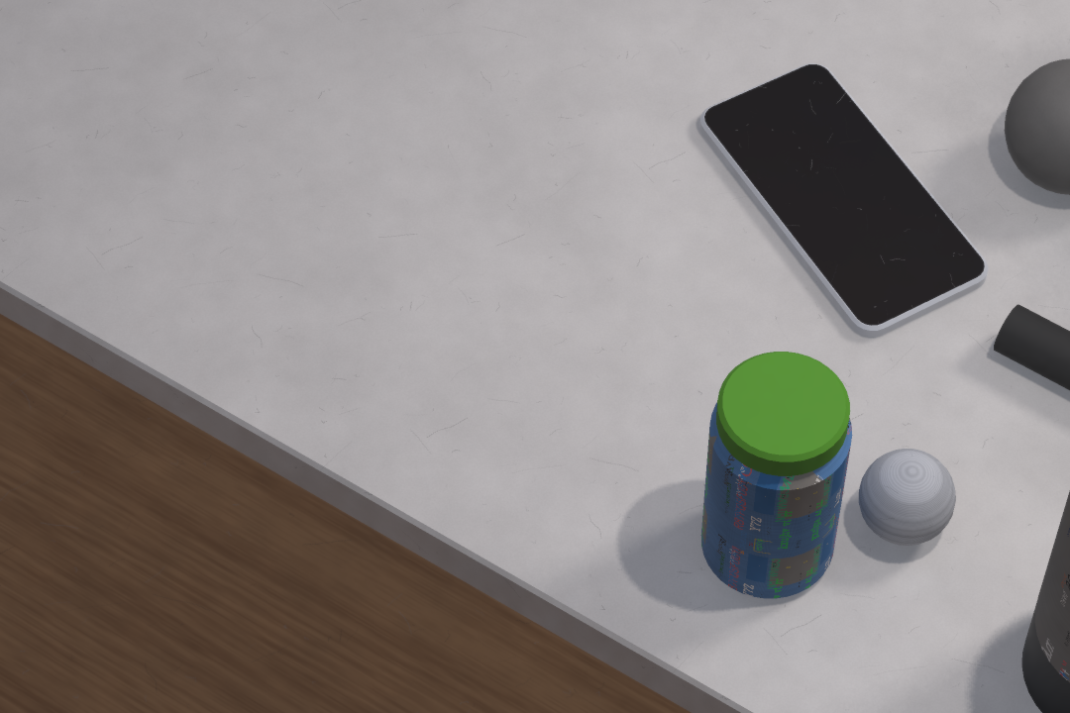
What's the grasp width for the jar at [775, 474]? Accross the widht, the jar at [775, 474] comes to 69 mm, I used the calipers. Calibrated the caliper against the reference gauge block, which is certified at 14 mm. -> 69 mm.
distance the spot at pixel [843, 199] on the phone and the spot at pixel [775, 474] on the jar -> 292 mm.
